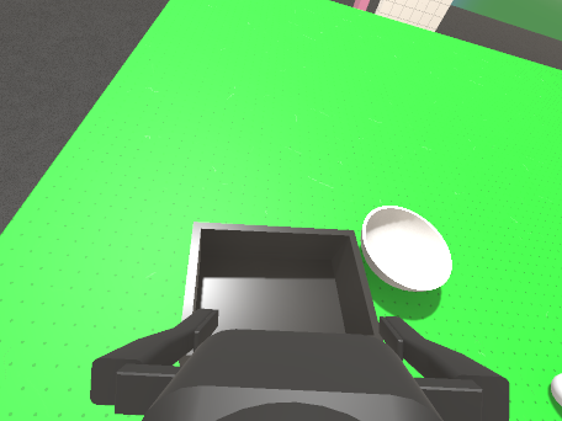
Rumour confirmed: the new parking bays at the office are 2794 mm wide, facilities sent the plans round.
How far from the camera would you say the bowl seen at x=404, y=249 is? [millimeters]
298 mm.
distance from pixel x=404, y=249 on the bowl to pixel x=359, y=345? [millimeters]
246 mm.
